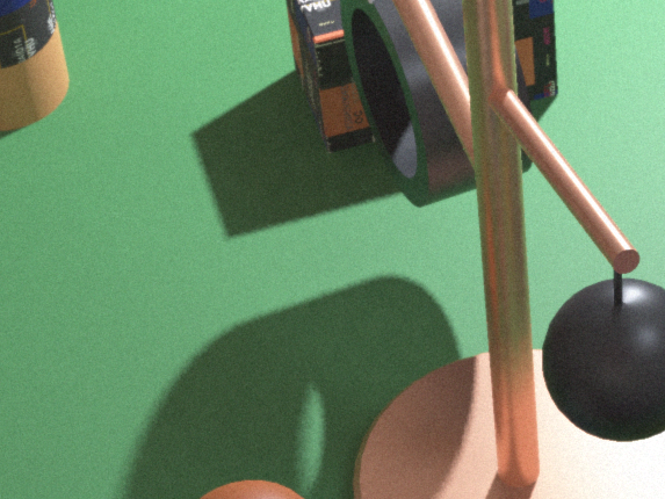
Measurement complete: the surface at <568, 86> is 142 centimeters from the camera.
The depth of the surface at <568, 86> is 142 centimeters.
